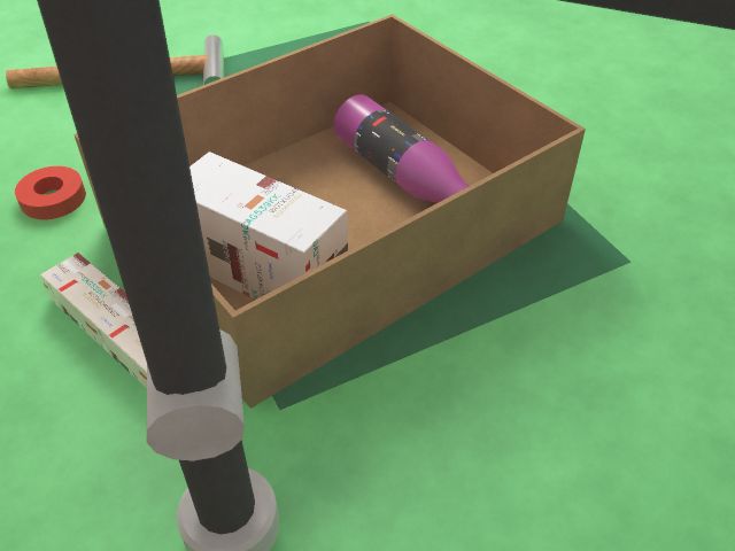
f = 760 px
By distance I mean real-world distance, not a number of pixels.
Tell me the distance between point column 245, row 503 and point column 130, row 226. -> About 27.1 cm apart.
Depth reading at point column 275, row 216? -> That's 68.3 cm.
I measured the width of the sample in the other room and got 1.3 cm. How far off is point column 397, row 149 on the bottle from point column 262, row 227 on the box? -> Close to 22.3 cm.
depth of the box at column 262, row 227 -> Depth: 67.2 cm.
